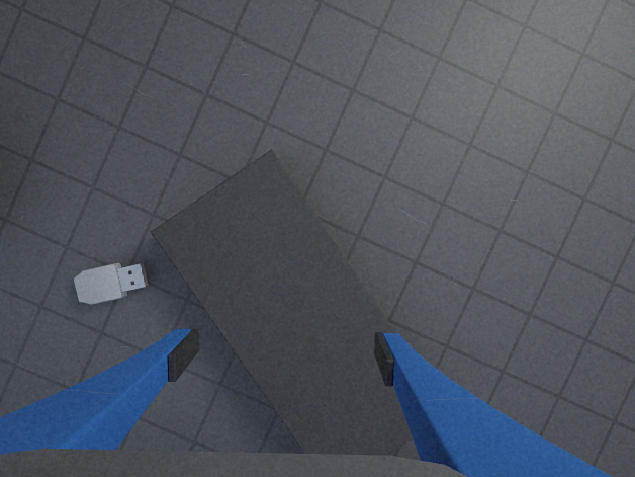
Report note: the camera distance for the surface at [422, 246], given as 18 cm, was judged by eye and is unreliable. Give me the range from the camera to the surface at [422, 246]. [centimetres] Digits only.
21.8
